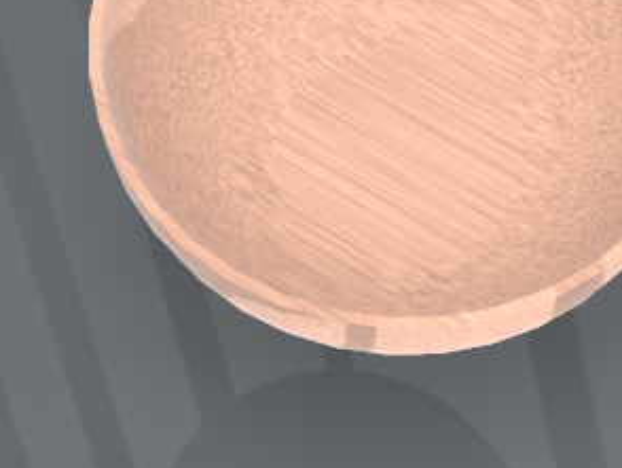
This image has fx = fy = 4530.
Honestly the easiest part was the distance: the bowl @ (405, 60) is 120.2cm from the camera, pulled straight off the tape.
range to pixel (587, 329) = 117.1cm.
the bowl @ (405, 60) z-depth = 120.2cm.
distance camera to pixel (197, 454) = 115.5cm.
